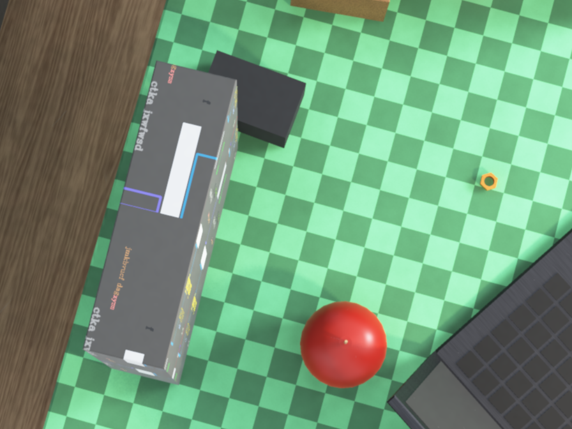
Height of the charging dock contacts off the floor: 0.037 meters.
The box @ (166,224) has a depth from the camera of 1.31 meters.
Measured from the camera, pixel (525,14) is 1.63 meters away.
